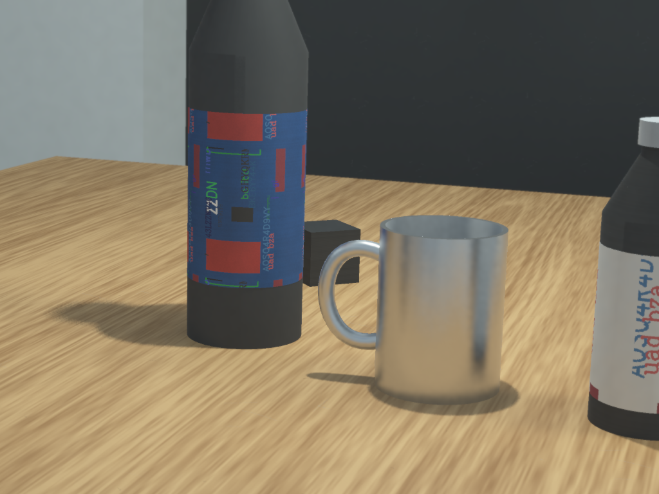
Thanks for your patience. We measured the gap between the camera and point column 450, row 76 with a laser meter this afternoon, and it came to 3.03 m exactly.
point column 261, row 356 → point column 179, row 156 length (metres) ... 1.95
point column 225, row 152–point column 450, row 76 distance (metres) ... 2.46
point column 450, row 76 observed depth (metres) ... 3.03
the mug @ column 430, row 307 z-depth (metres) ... 0.55
